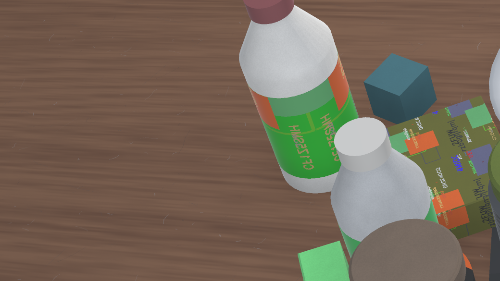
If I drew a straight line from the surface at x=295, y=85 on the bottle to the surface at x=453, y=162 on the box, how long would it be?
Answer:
~11.4 centimeters
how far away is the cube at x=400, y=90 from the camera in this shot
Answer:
~98.1 centimeters
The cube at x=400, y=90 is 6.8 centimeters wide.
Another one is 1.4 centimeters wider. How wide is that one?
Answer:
8.2 centimeters
